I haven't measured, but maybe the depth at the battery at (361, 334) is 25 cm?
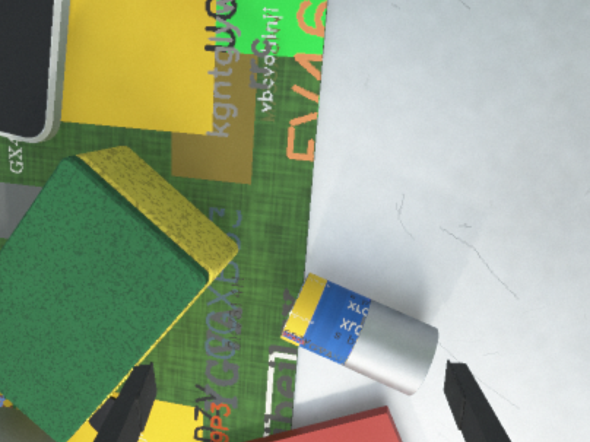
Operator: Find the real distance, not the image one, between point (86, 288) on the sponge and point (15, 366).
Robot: I get 4.6 cm.
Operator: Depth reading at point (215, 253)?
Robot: Approximately 18.8 cm.
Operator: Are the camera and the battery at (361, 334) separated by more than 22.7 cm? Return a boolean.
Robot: False
